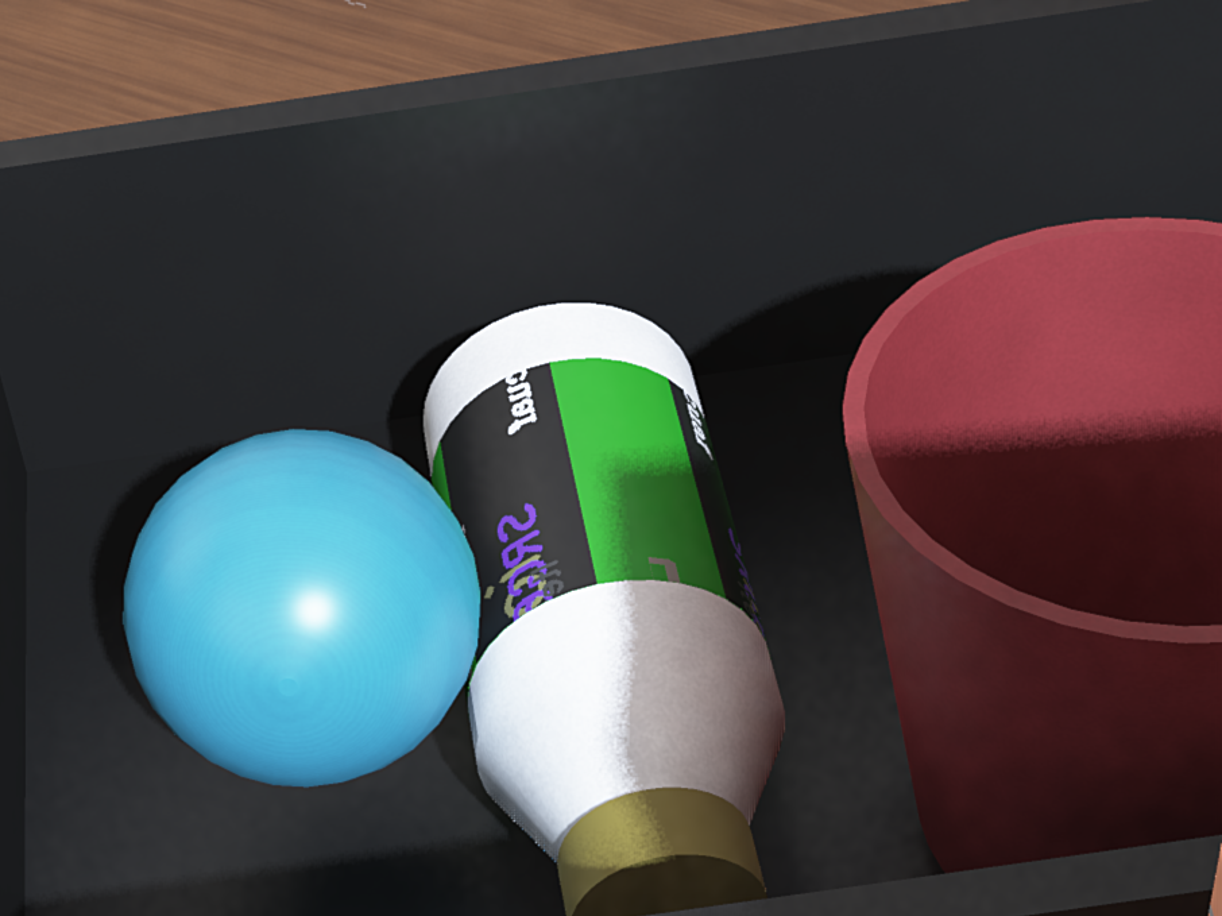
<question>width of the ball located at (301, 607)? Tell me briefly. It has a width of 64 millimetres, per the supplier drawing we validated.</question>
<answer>64 millimetres wide.</answer>
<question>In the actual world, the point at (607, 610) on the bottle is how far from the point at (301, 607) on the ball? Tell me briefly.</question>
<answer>Straight line: 57 millimetres.</answer>
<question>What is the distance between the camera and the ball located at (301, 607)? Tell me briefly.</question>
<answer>The camera is 456 millimetres from the ball located at (301, 607).</answer>
